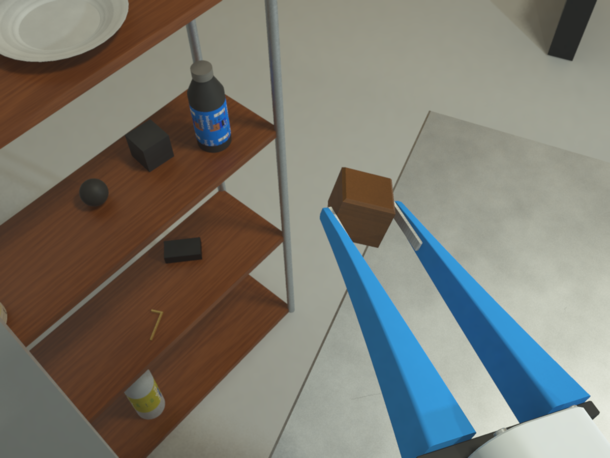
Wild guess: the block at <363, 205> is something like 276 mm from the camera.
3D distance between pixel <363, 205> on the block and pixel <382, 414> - 186 mm
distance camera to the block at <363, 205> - 293 mm
